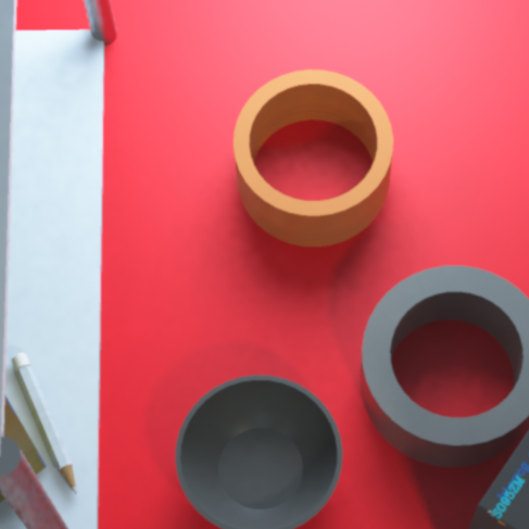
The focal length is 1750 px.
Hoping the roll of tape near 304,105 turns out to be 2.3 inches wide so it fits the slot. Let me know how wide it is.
3.6 inches.
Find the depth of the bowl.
40.2 inches.
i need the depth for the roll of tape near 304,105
42 inches.
